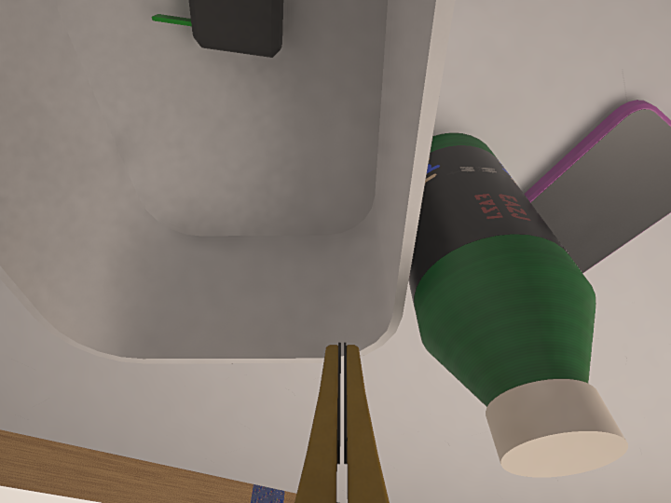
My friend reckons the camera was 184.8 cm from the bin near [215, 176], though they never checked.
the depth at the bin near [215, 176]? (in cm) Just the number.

19.2

